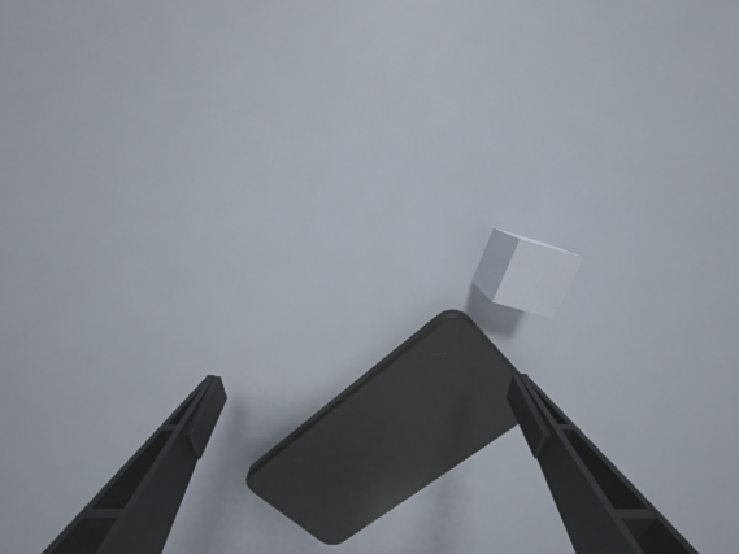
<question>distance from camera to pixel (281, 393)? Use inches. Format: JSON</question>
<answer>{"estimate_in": 6.8}</answer>
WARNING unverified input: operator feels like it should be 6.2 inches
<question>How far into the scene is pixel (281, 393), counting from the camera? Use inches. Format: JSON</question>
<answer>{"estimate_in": 6.8}</answer>
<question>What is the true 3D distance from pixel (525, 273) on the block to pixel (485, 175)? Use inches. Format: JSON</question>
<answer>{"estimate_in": 1.8}</answer>
